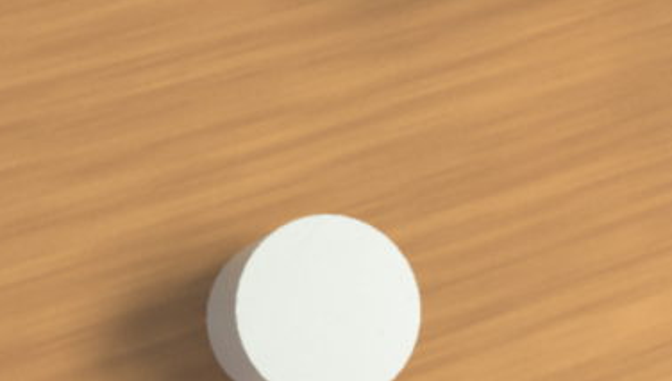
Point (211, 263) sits 18.2 centimetres from the camera.
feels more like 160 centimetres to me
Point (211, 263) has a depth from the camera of 18.2 centimetres.
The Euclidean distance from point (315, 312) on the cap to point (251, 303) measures 0.9 centimetres.
